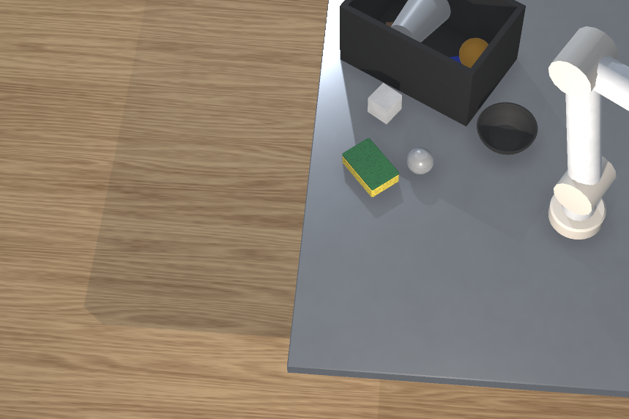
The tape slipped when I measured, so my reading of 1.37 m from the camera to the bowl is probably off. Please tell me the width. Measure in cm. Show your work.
Depth ≈ 264.4 cm
Endpoints: (477, 128), (537, 128)
Apparent size = 537 − 477 = 60 px
Focal length ≈ 1360 px
Physical size = depth × apparent size ÷ focal length = 264.4 × 60 ÷ 1360 = 11.7 cm
